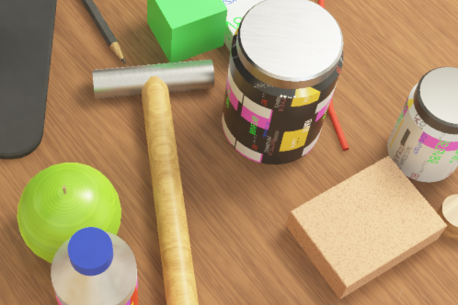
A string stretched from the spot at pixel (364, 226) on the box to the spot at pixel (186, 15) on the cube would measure 9.6 inches.
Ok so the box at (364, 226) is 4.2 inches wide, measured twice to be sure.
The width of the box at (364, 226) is 4.2 inches.
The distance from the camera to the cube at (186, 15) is 30.3 inches.
